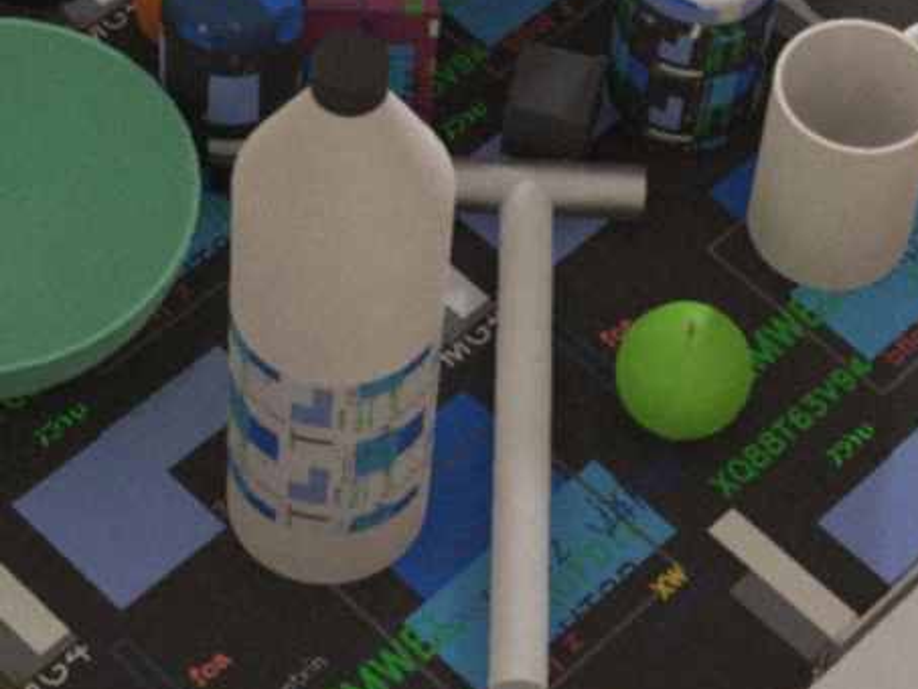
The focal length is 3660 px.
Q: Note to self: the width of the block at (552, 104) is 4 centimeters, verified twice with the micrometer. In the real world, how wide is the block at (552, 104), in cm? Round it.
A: 4 centimeters.
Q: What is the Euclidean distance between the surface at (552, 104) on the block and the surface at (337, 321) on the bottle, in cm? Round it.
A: 27 centimeters.
